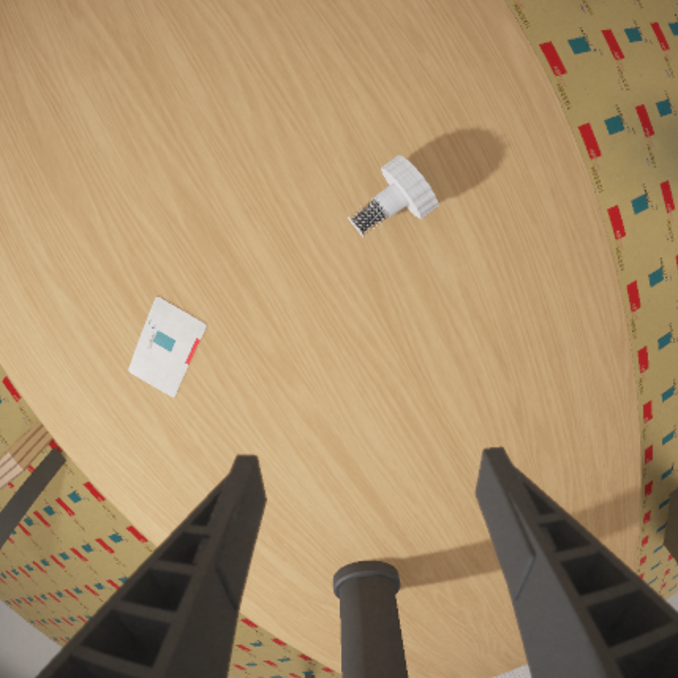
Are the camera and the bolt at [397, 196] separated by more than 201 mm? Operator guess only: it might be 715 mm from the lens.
Yes.
